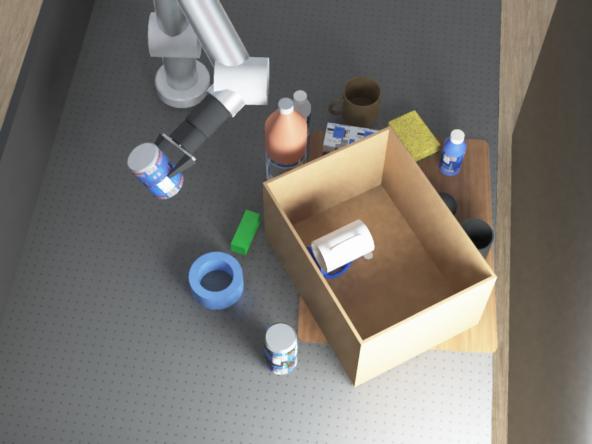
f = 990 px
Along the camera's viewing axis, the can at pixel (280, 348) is 1.94 m out.
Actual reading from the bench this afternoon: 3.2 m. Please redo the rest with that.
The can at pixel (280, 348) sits 3.2 m from the camera.
